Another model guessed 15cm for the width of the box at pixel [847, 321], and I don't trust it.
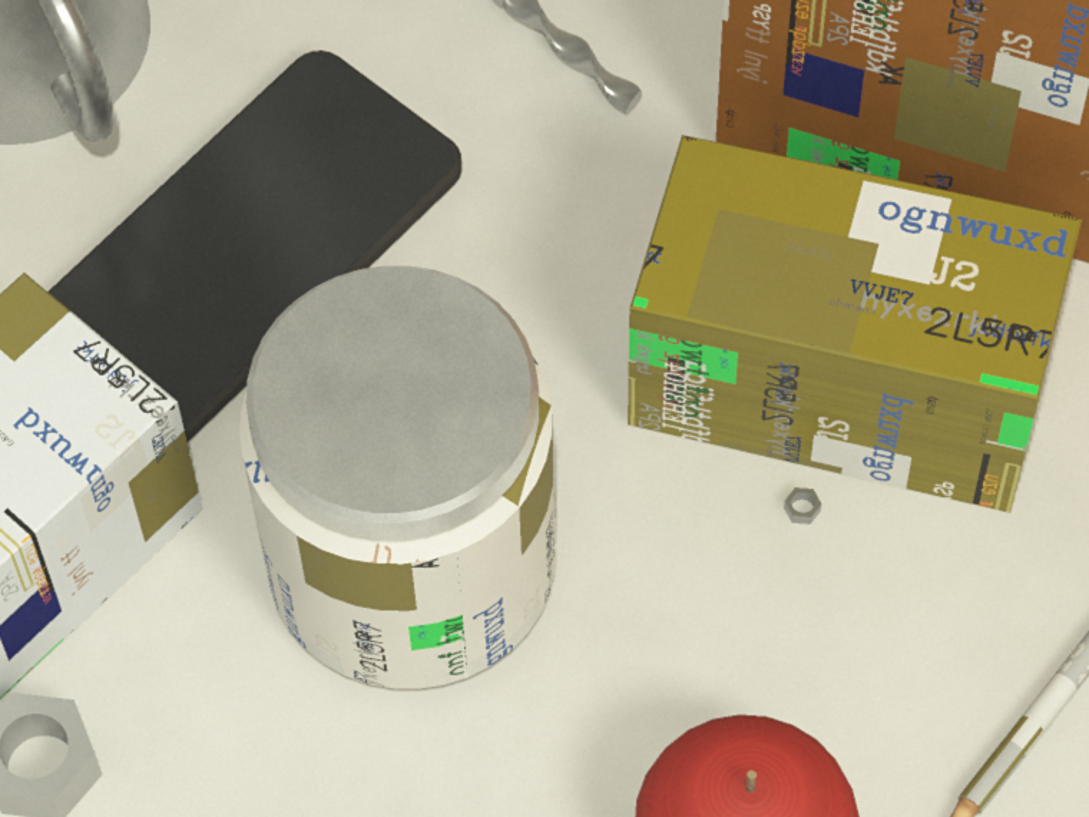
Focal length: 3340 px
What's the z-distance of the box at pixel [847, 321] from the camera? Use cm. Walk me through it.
Actual span: about 11.7 cm
Edges: (641, 272), (1045, 366)
Apparent span = sqrt((1045 - 641)^2 + (366 - 272)^2) = 415 px
Distance = focal length * actual span / apparent span = 3340 * 11.7 / 415 = 94.2 cm
